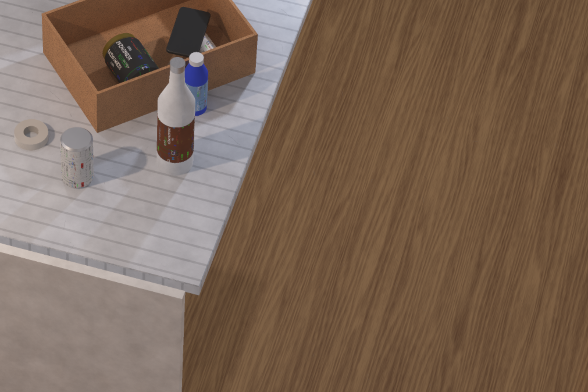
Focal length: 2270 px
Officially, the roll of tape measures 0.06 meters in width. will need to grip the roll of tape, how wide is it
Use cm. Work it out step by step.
Physical span ≈ 6.0 cm (as stated)
There's nothing to calculate: the width is 6.0 cm.
